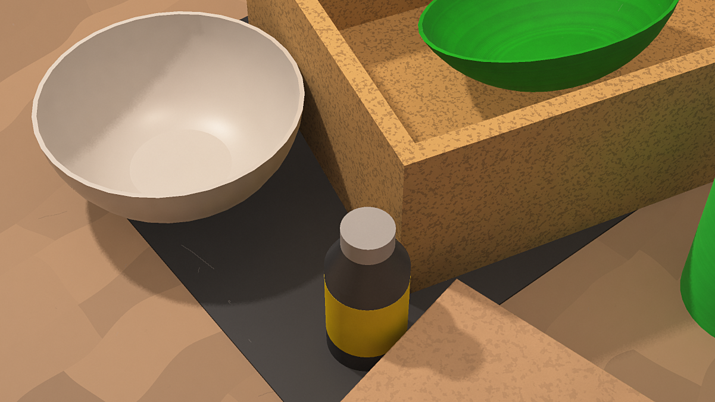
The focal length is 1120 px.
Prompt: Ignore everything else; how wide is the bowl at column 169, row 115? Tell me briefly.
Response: 17cm wide.

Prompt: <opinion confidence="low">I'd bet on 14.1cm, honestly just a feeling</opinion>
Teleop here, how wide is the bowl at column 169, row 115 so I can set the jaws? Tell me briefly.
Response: Close to 17cm.

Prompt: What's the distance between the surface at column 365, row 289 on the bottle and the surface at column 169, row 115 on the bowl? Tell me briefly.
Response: Around 25.7cm, point to point.

